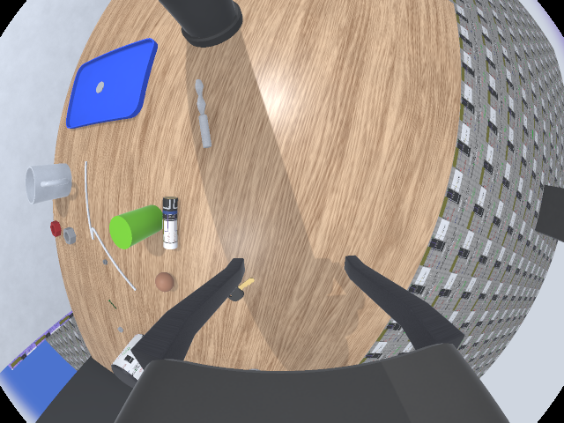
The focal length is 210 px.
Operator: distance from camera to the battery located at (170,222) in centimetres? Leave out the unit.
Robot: 24.3
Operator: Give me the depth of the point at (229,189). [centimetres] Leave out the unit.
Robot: 25.3
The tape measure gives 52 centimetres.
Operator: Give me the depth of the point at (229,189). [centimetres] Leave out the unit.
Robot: 52
